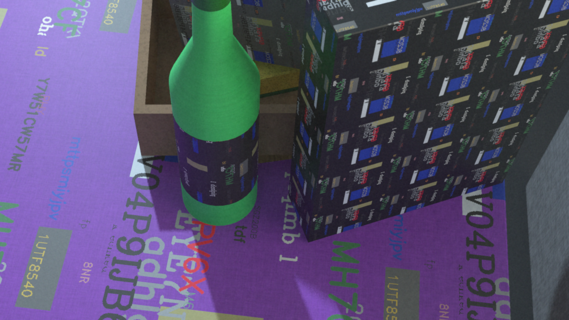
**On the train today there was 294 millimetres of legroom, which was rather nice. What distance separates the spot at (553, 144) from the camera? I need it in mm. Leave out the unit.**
1748

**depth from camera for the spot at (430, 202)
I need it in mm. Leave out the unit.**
844

